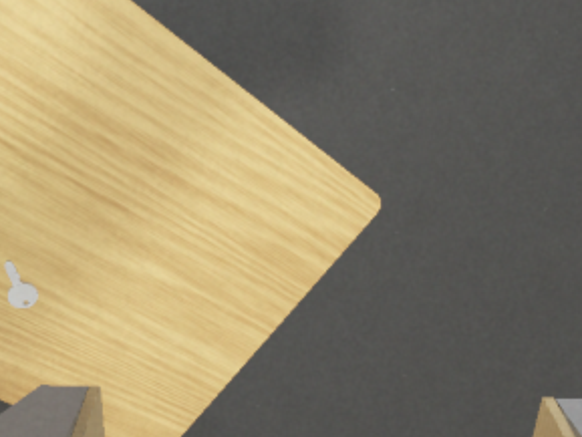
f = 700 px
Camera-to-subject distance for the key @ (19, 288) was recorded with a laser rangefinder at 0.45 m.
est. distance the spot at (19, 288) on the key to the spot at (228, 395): 0.188 m
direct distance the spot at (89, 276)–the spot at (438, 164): 0.26 m
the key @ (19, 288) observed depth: 0.45 m
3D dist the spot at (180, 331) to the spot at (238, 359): 0.056 m
